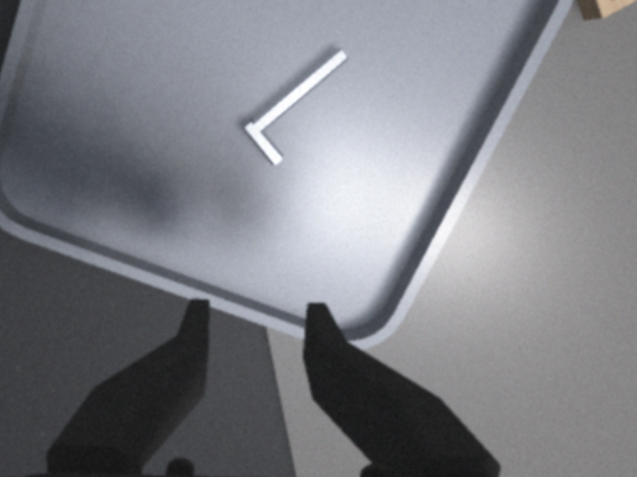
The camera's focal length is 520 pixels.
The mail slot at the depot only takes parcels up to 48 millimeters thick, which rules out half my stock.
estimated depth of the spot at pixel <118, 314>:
229 millimeters.
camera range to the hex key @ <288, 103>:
203 millimeters.
